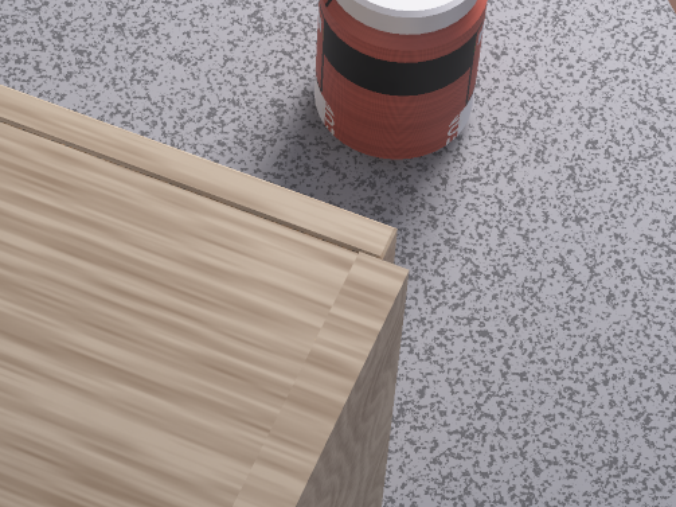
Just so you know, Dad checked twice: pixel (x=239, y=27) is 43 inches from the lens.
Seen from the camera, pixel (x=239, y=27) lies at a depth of 43 inches.
